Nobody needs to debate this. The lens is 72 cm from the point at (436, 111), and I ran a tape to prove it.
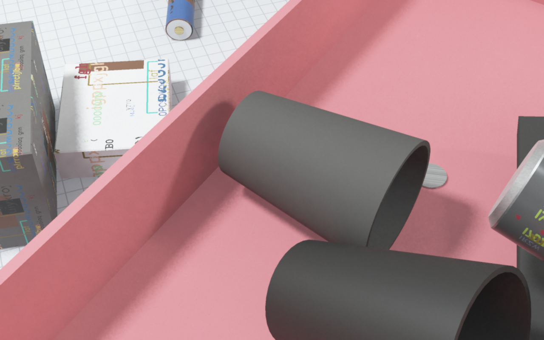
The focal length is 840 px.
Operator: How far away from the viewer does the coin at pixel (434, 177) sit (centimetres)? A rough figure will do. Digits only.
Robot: 66
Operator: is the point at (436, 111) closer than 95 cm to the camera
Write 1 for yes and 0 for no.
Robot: 1
